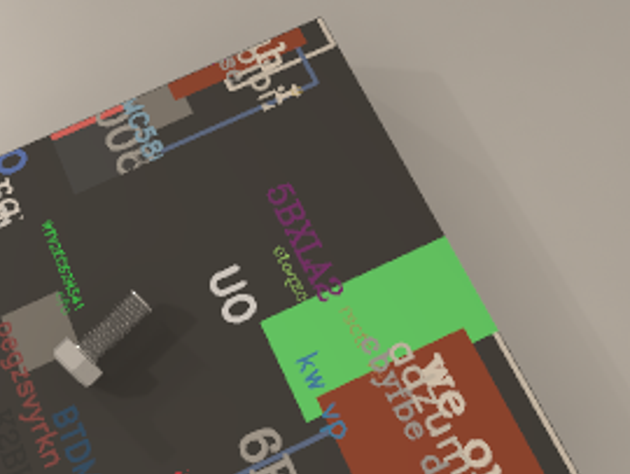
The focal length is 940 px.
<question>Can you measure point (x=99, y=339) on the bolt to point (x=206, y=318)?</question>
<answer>0.029 m</answer>
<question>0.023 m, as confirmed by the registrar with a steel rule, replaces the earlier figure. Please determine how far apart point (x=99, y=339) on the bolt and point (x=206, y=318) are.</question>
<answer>0.023 m</answer>
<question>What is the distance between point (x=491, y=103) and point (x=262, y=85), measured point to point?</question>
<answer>0.061 m</answer>
